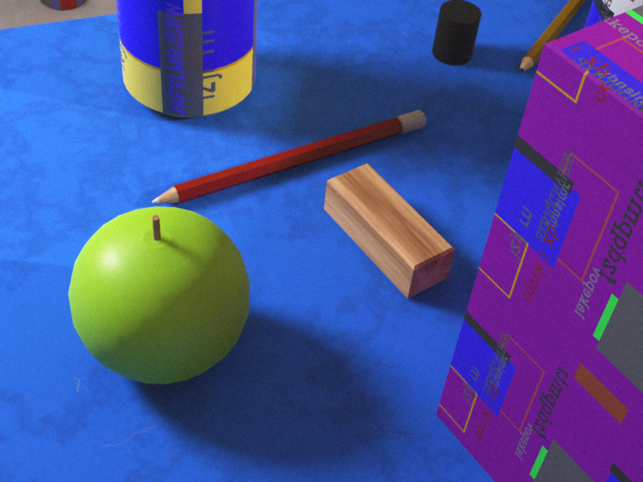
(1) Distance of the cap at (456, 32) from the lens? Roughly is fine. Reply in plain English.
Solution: Roughly 0.51 m from the viewpoint.
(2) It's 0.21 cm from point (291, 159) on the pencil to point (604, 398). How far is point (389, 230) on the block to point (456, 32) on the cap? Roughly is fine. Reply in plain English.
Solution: ~0.15 m
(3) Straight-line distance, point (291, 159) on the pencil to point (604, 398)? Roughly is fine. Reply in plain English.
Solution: About 0.21 m, going by the photo. Is 0.21 cm a typo?
